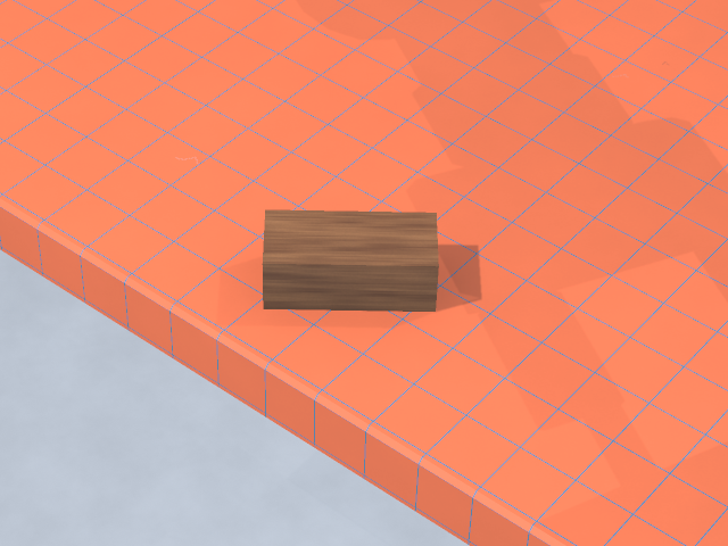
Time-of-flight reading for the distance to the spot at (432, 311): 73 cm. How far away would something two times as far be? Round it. 146 cm
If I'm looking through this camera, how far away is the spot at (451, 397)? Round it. roughly 70 cm
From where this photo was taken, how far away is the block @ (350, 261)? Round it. roughly 71 cm
